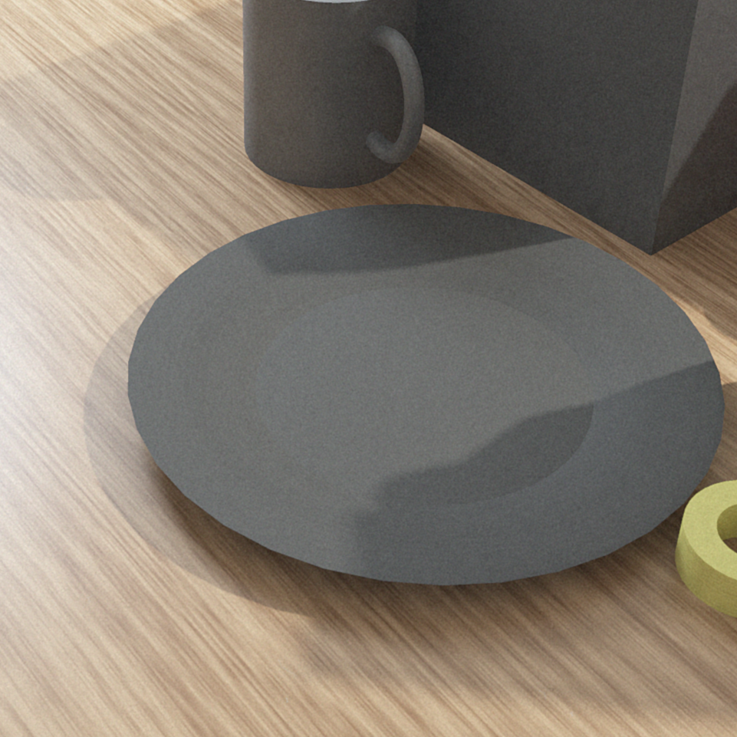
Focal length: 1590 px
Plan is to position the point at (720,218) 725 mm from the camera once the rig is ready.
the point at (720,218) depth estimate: 808 mm
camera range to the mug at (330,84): 777 mm
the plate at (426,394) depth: 684 mm
